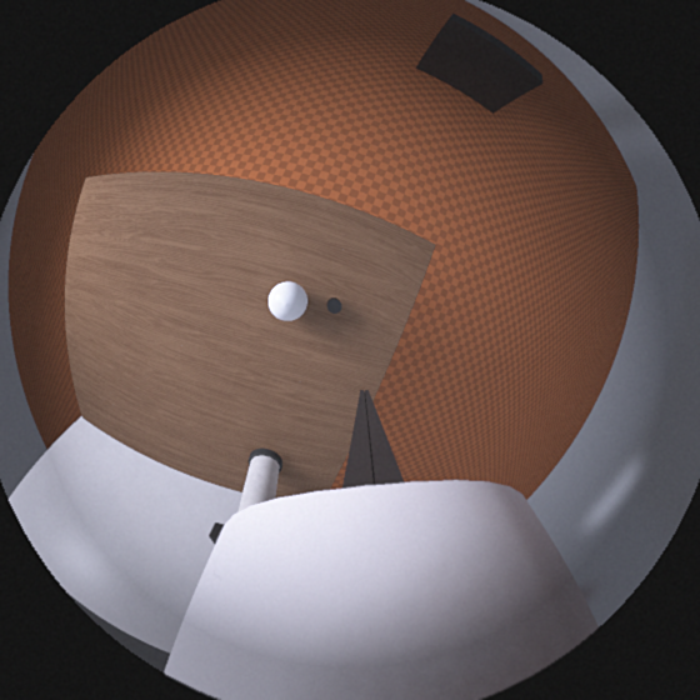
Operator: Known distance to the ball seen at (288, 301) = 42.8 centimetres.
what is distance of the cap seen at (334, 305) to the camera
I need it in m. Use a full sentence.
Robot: The depth of the cap seen at (334, 305) is 0.489m.
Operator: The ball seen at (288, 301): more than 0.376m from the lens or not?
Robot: Yes.
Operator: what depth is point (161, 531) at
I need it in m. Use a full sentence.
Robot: Relative to the camera, point (161, 531) sits at a depth of 0.393m.
